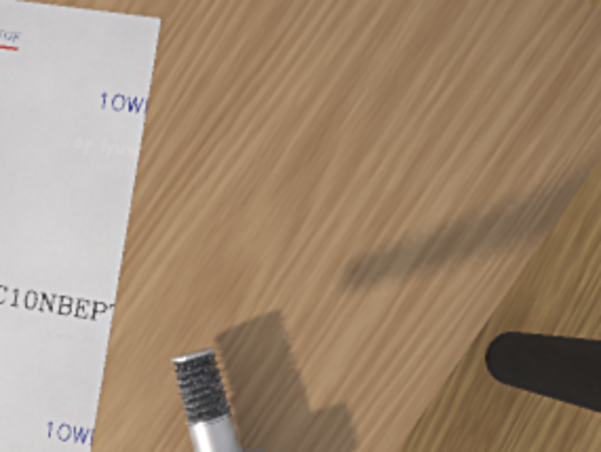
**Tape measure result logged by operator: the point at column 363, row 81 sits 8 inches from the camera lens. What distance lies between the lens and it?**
8 inches

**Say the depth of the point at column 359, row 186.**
7.8 inches

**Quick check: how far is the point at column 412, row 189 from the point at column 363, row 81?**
1.7 inches

